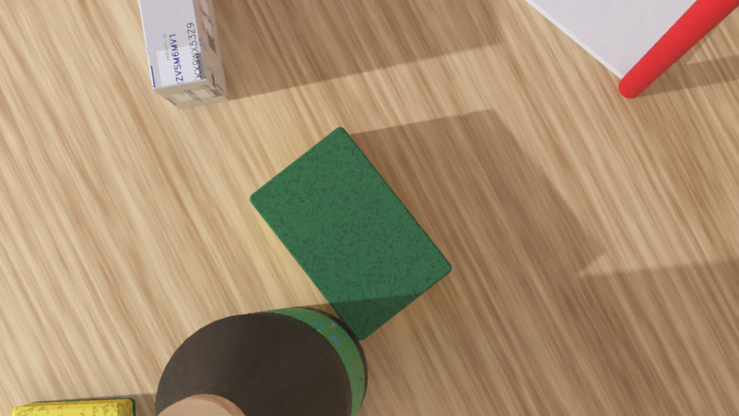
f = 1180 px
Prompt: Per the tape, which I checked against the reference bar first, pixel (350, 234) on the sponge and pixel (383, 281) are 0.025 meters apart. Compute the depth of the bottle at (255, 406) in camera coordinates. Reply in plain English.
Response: 0.325 meters.

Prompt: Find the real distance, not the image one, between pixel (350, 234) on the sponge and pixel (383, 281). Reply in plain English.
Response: Straight line: 0.025 meters.

